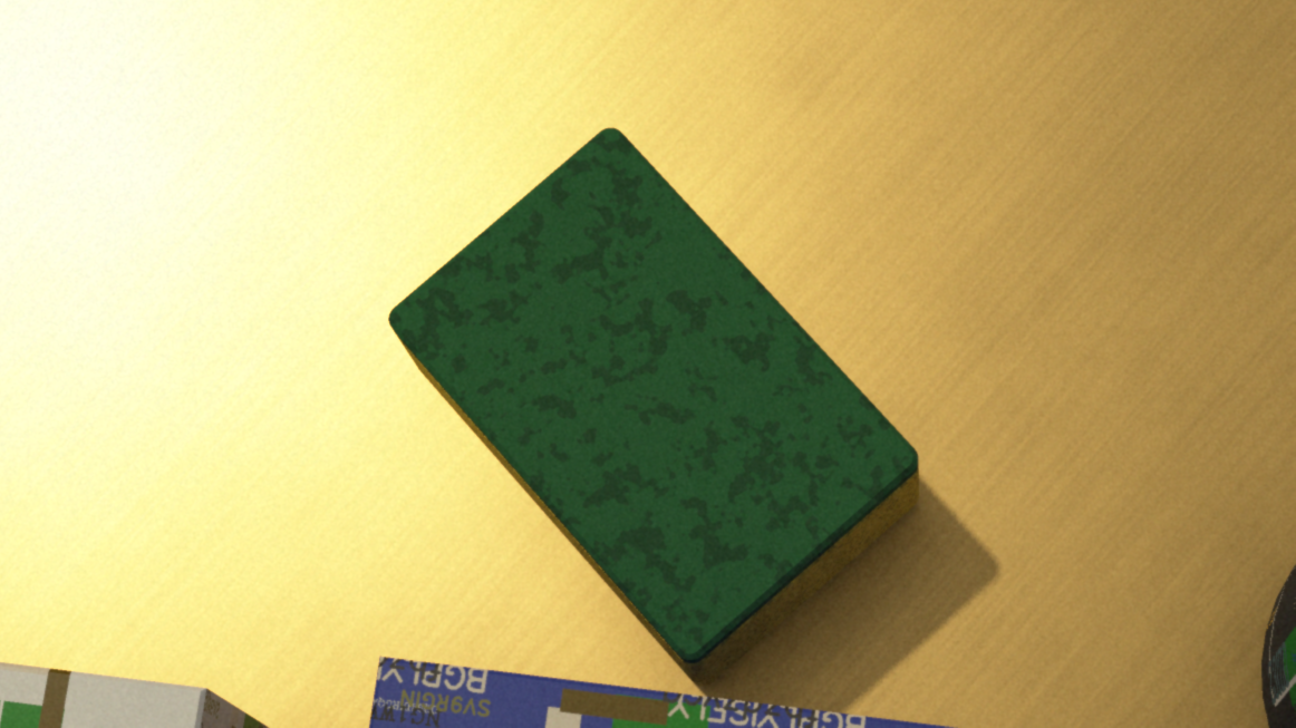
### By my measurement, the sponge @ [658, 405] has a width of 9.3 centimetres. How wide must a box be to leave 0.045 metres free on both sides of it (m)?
0.183 metres

